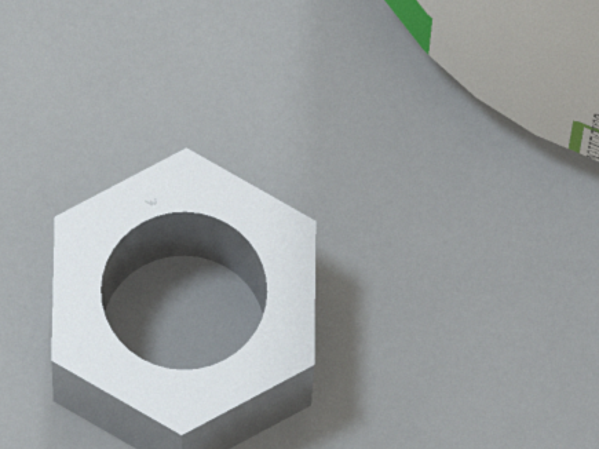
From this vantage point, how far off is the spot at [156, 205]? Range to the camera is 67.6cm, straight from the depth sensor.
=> 67.6cm
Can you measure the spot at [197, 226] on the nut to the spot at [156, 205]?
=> about 0.6cm
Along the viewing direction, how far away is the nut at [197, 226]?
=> about 68cm
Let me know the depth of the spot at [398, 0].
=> about 68.7cm
